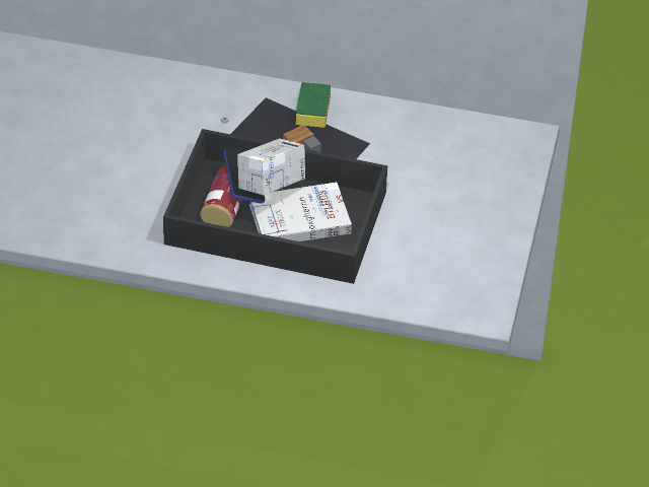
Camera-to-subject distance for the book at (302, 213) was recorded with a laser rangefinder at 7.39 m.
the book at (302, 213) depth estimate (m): 7.39
